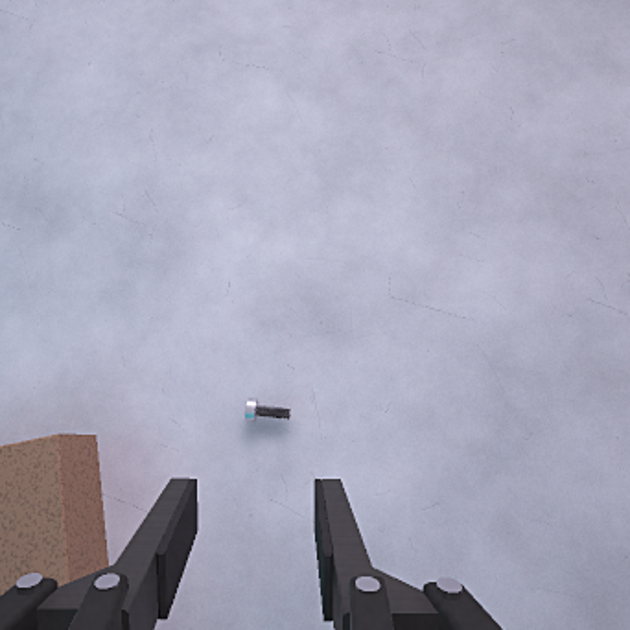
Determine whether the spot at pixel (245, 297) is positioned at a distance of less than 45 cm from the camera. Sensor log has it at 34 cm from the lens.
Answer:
yes
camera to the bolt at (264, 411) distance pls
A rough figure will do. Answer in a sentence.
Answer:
The camera is 31 cm from the bolt at (264, 411).
